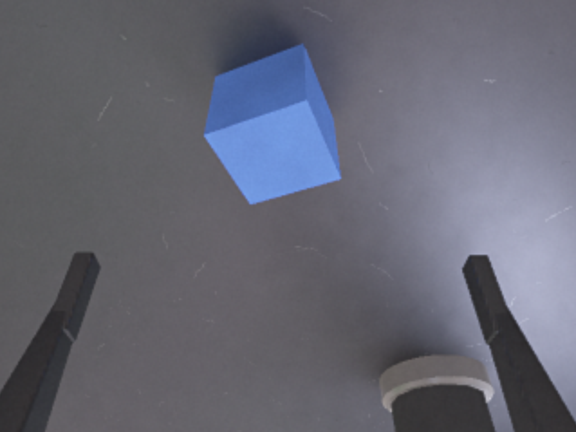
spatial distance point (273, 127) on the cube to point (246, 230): 4 inches.
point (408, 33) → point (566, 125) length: 3 inches.
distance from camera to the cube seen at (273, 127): 6 inches.
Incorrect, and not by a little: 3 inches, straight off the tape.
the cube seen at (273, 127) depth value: 3 inches.
